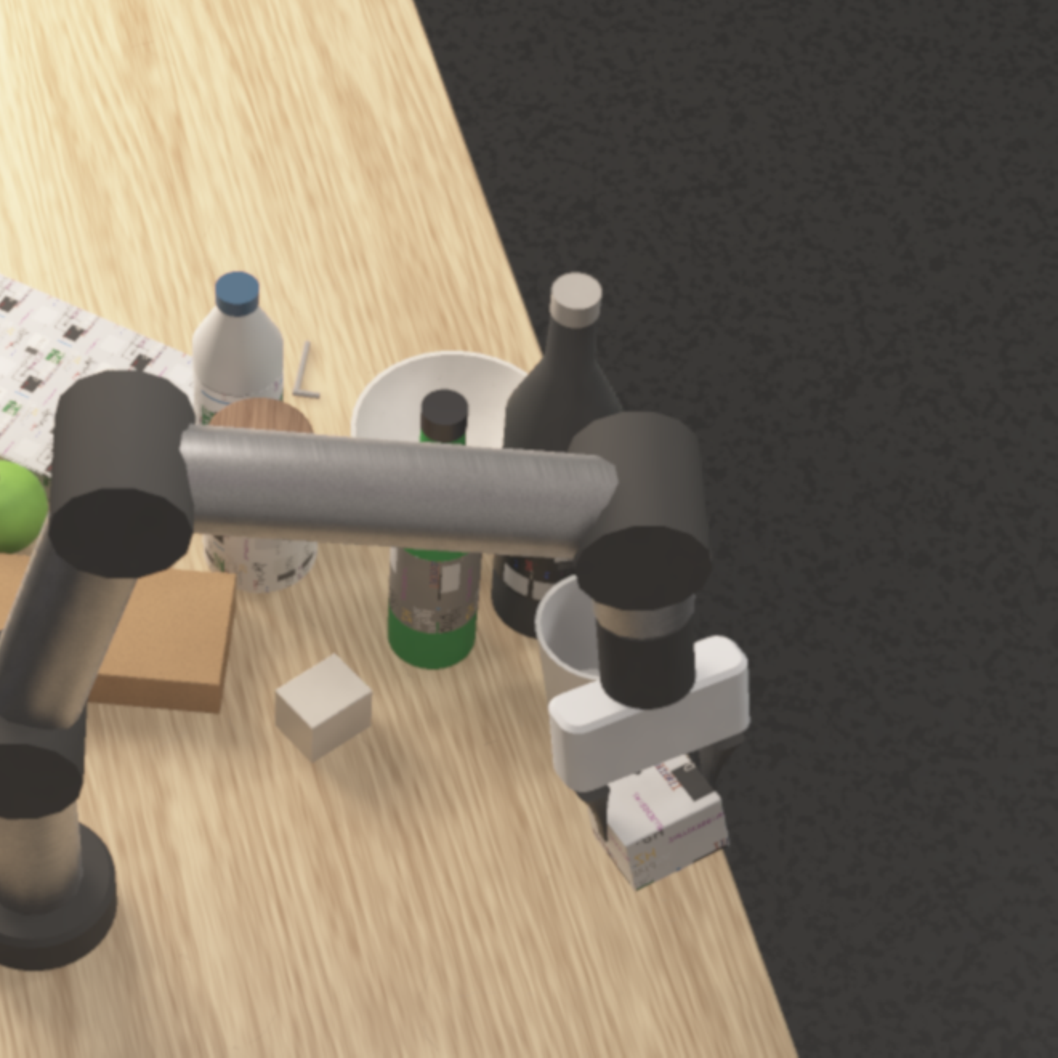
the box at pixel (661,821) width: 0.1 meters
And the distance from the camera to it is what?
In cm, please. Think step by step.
True span = 10.0 cm (given)
Edge pixels: (603, 847), (713, 792)
Span in pixels = √((713 − 603)² + (847 − 792)²) = 123 px
Focal length ≈ 3450 px
Depth = focal length × true span ÷ span in pixels = 3450 × 10.0 ÷ 123 = 280.5 cm
